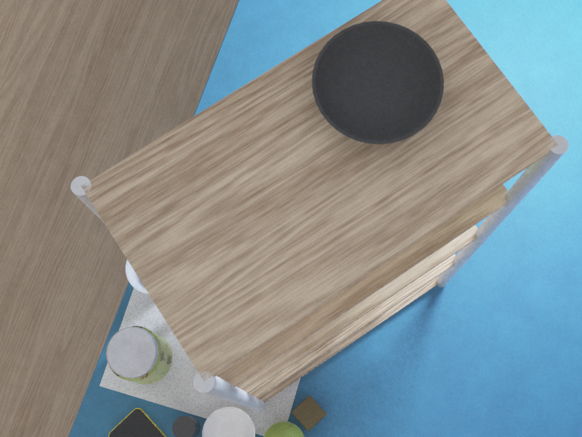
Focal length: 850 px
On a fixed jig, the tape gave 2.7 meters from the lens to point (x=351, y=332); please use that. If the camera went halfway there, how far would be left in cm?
135 centimeters

